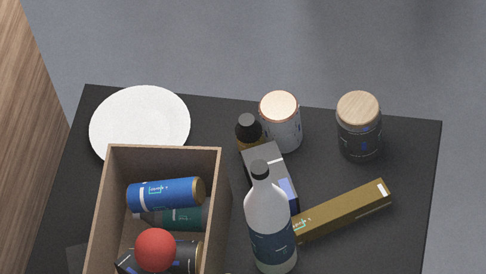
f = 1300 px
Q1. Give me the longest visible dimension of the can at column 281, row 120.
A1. Approximately 0.12m.

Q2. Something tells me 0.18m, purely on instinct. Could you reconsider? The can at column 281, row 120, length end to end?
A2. Approximately 0.12m.

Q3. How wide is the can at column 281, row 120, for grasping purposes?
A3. Approximately 0.07m.

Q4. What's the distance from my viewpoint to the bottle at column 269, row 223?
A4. Approximately 2.17m.

